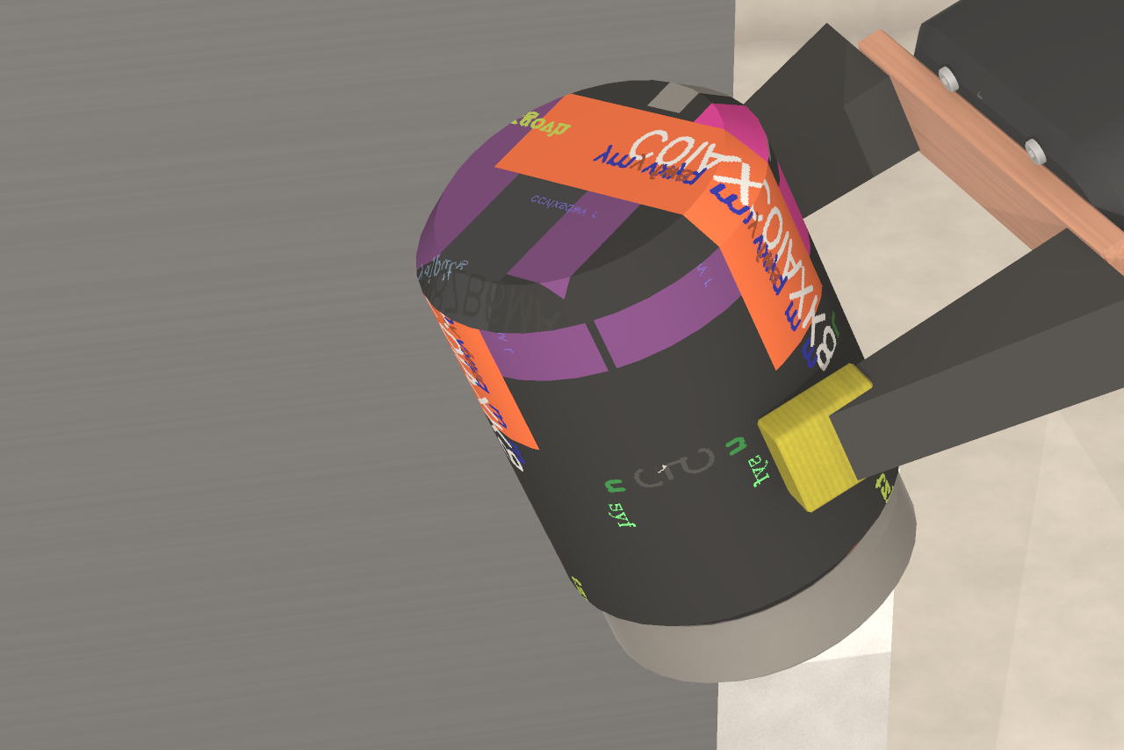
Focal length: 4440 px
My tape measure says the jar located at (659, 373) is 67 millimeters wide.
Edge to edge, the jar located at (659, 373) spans 67 millimeters.
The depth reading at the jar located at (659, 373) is 780 millimeters.
